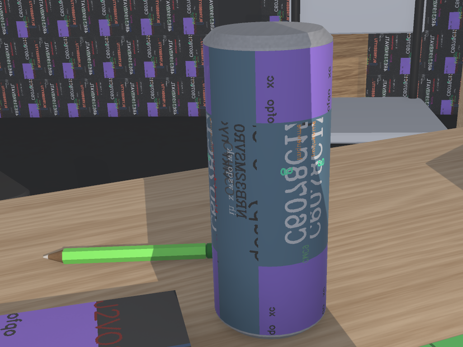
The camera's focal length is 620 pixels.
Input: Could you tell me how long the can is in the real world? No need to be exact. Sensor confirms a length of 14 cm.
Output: 14 cm.
